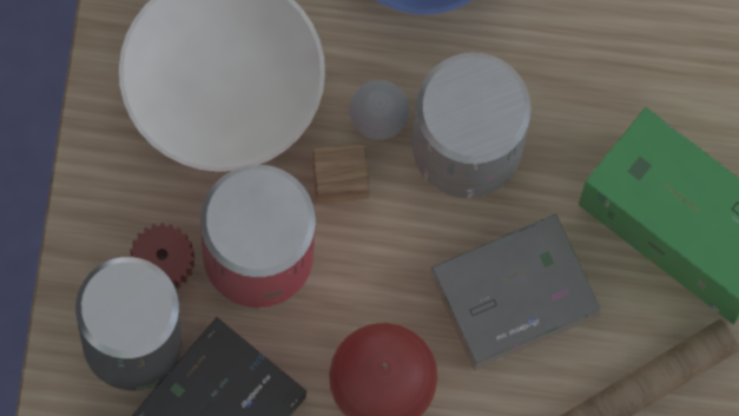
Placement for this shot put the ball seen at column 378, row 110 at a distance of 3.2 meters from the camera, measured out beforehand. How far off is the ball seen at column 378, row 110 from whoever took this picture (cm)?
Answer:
320 centimetres
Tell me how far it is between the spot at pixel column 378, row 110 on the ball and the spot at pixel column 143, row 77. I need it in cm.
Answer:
Roughly 16 centimetres
